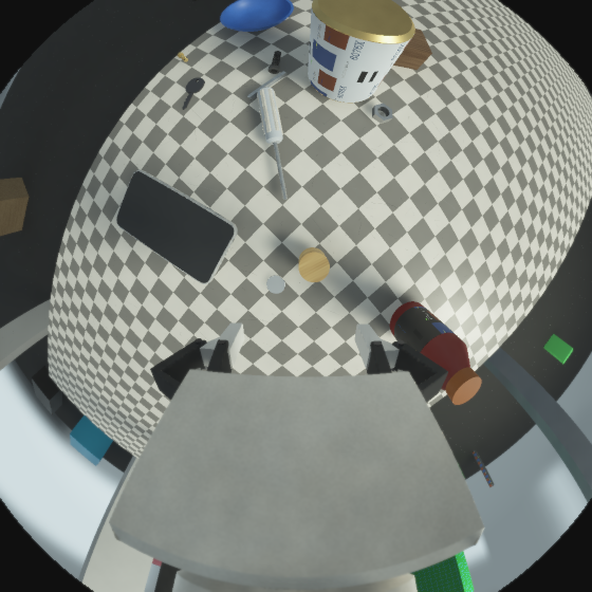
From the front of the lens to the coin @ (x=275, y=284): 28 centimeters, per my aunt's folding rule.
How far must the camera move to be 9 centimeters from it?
That comes to 19 centimeters.
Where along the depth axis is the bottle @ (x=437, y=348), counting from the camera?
That's 19 centimeters.
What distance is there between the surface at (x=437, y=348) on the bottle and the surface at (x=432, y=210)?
It comes to 17.8 centimeters.
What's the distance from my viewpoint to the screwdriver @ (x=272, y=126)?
It's 19.6 centimeters away.
